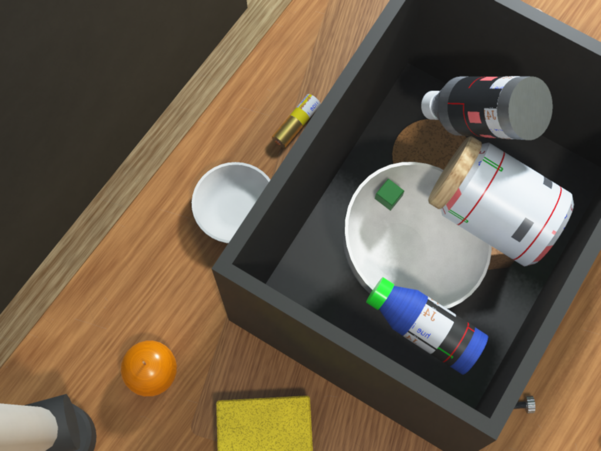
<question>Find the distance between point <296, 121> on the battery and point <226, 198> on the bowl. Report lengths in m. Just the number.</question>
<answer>0.123</answer>
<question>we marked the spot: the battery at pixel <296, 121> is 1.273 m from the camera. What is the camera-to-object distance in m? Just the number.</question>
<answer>1.273</answer>
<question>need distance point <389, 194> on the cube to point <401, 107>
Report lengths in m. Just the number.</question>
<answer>0.219</answer>
